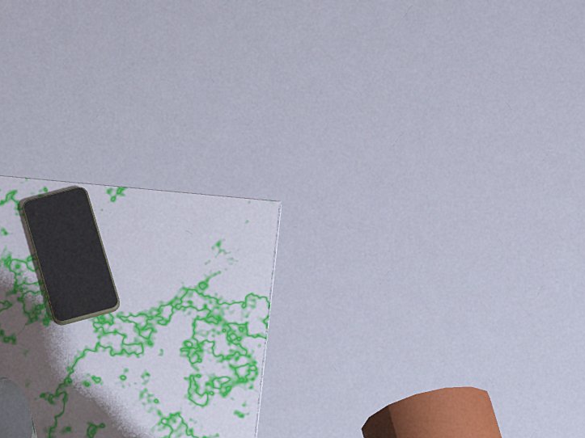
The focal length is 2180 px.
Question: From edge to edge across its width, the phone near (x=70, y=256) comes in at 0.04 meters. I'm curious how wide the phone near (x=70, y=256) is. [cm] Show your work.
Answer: Real size ~ 4.0 cm (your figure)
No estimate is needed, so the answer is 4.0 cm.
